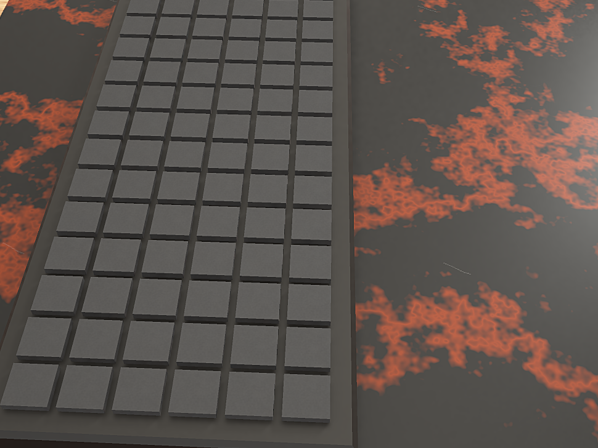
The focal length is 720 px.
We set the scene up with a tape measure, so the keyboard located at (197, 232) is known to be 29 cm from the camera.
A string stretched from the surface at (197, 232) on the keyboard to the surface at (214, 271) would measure 2 cm.
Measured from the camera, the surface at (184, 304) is 27 cm away.
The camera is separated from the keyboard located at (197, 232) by 29 cm.
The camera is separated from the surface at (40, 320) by 26 cm.
